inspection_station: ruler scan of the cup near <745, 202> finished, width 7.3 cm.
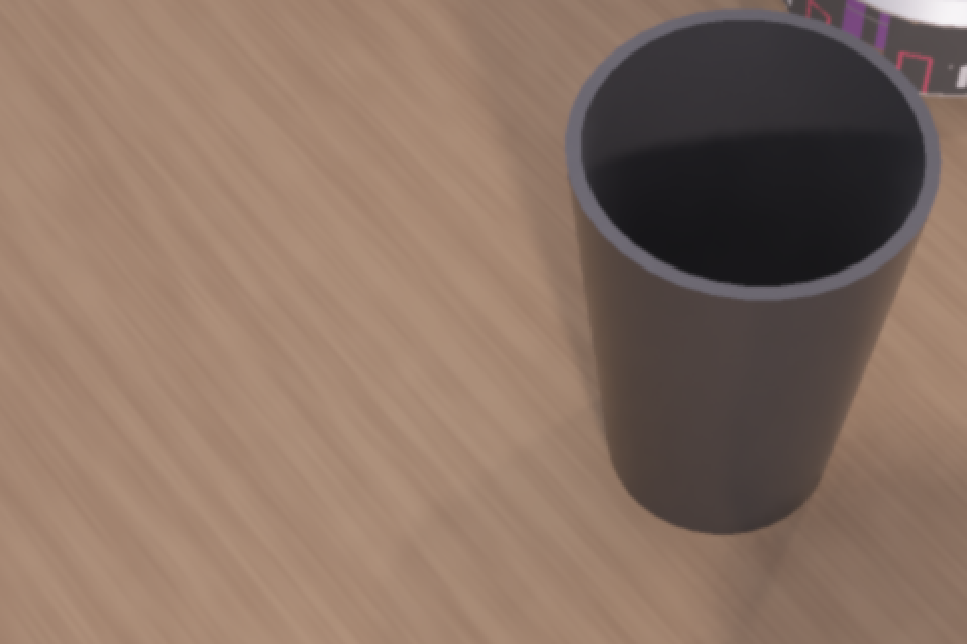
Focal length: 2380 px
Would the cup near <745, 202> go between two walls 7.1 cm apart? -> No.
